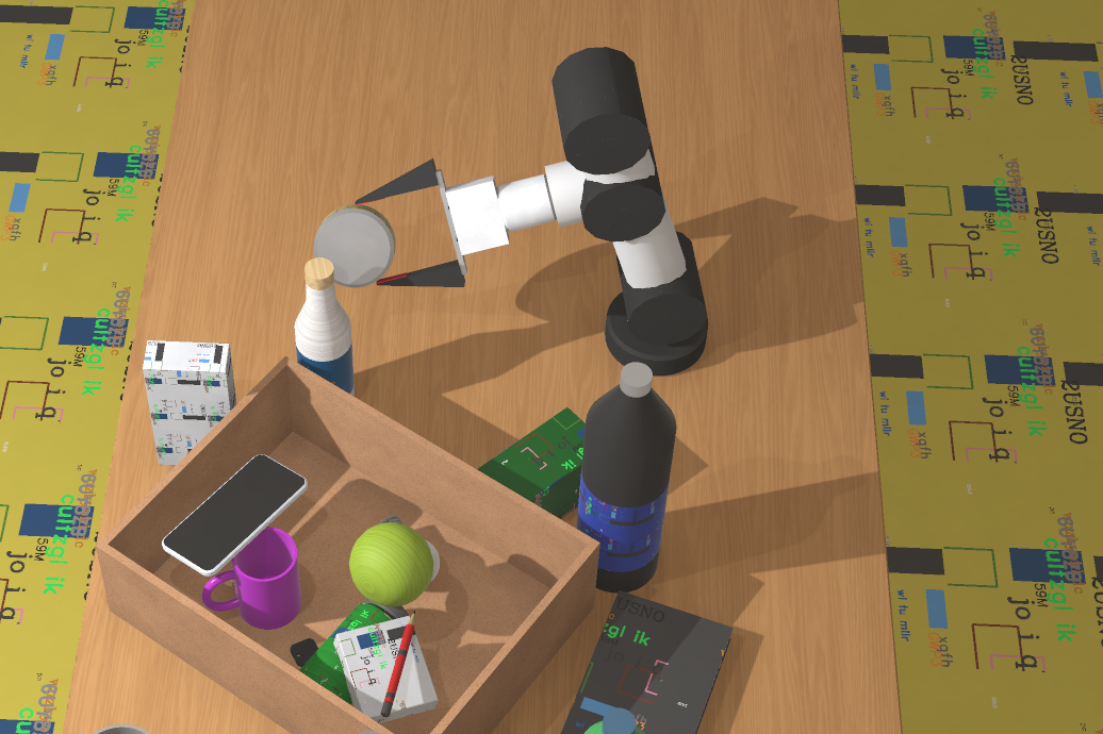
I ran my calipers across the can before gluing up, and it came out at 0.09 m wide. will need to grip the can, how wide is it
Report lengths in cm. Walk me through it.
True size ≈ 9.0 cm (as stated)
There's nothing to calculate: the width is 9.0 cm.
